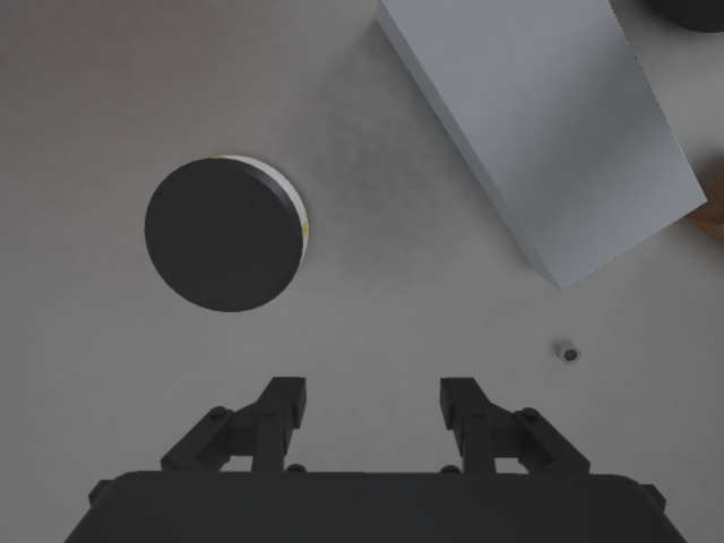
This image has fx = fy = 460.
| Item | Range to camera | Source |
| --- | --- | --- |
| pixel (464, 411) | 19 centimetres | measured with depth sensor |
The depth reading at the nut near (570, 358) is 41 centimetres.
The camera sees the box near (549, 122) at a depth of 31 centimetres.
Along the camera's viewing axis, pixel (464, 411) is 19 centimetres out.
